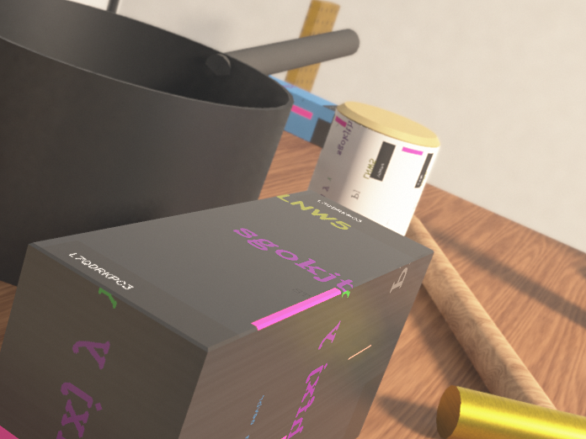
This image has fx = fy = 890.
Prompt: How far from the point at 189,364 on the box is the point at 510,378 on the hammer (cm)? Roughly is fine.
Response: 29 cm

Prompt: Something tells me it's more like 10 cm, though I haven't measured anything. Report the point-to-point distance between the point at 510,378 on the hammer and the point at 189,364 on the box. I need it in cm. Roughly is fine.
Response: 29 cm

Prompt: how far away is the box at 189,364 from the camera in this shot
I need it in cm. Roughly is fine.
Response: 24 cm

